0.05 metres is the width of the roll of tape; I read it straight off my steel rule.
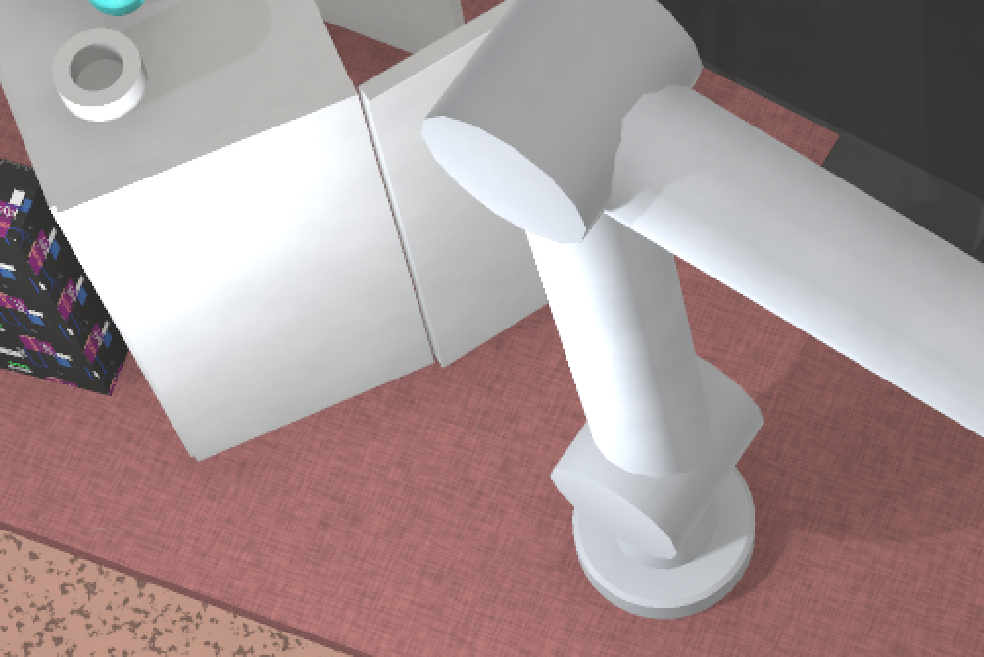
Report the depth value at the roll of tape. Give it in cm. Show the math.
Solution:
Physical size = 5.0 cm (as stated)
Opposite edges: (59, 95), (138, 55)
Size in pixels = √((138 - 59)² + (95 - 55)²) = 89 px
Focal length ≈ 2600 px
Depth = focal length × physical size / size in pixels = 2600 × 5.0 / 89 = 146.1 cm
